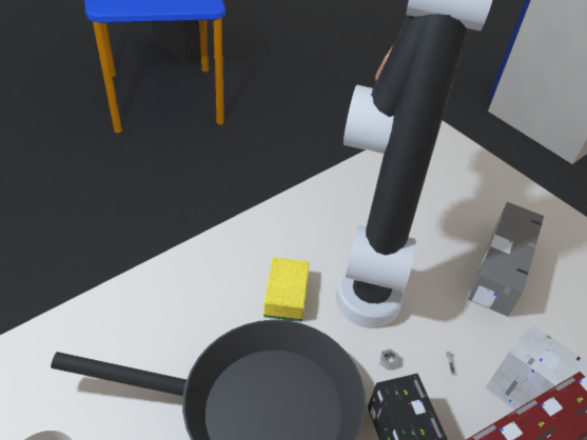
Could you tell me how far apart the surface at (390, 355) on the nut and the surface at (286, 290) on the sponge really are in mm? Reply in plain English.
Looks like 188 mm.
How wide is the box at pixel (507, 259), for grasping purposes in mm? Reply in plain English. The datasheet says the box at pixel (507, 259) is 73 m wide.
It looks closer to 73 mm, so I'd double-check that 73 m.
